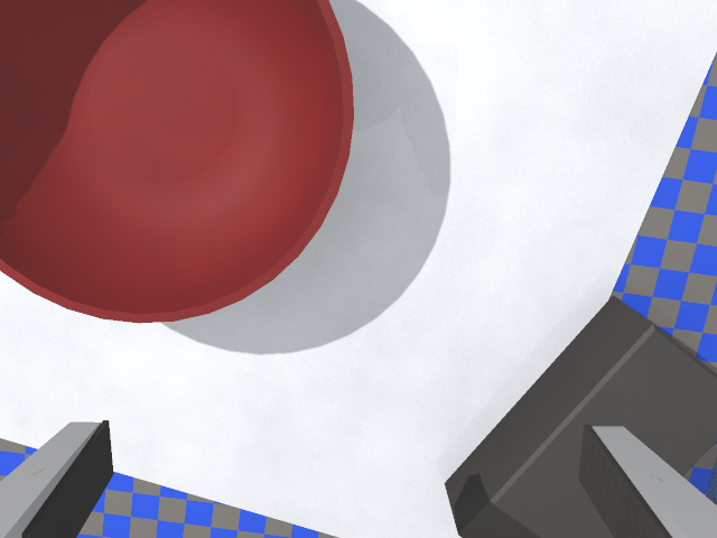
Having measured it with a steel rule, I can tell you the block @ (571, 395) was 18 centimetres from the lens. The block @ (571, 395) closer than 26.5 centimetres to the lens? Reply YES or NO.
YES
